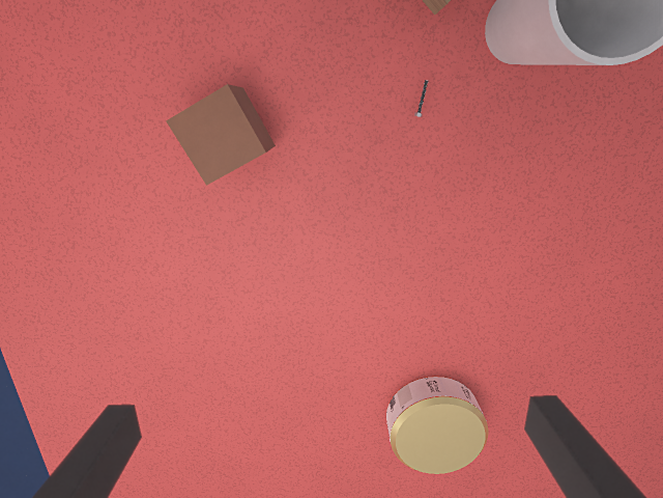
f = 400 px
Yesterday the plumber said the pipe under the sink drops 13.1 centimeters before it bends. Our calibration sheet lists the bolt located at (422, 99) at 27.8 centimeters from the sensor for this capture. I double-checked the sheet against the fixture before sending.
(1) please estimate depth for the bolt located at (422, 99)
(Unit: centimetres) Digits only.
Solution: 27.8
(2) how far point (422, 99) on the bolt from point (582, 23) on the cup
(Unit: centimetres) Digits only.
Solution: 10
